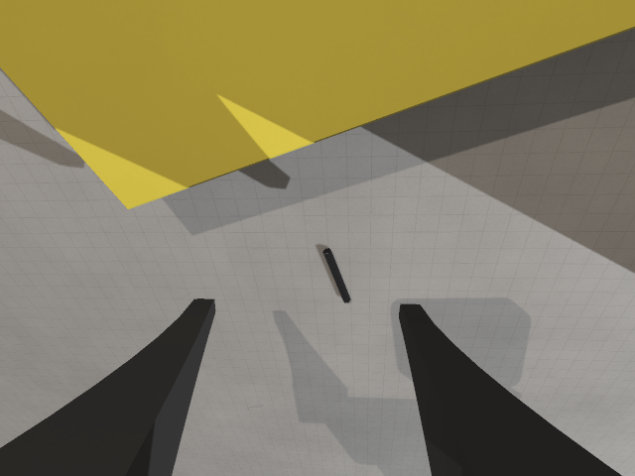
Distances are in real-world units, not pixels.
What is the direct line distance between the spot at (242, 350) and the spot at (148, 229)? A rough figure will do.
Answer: 3 inches
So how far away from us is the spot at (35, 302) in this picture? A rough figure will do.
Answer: 8 inches
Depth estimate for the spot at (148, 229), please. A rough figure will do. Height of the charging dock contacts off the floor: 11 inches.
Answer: 7 inches
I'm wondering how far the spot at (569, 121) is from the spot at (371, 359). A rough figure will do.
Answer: 5 inches
